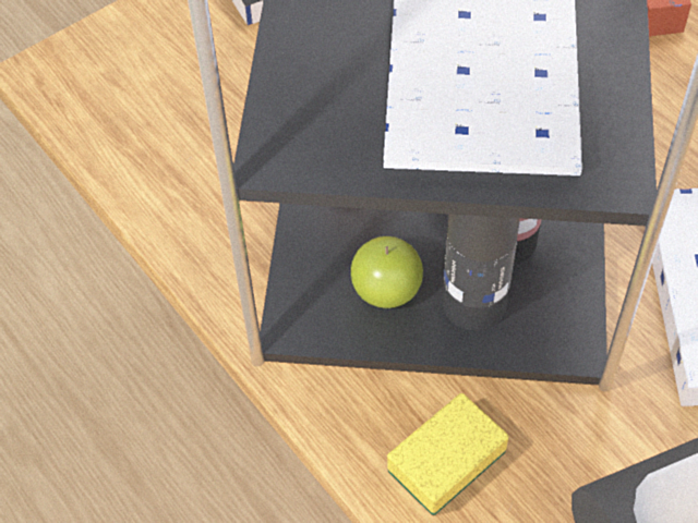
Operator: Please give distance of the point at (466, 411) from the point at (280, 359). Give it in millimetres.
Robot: 182 millimeters
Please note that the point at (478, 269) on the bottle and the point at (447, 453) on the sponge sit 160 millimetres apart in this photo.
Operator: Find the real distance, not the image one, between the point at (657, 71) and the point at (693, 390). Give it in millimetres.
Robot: 405 millimeters
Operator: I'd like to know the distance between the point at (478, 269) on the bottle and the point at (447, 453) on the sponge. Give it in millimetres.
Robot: 160 millimeters
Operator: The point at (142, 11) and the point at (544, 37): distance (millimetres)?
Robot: 576 millimeters
